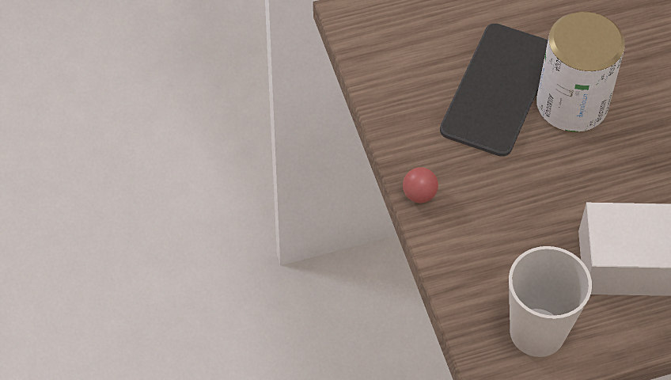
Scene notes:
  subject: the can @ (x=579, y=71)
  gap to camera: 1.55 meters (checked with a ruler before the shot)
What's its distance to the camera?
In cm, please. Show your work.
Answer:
Depth ≈ 155.0 cm (from the question)
So the depth is 155.0 cm.
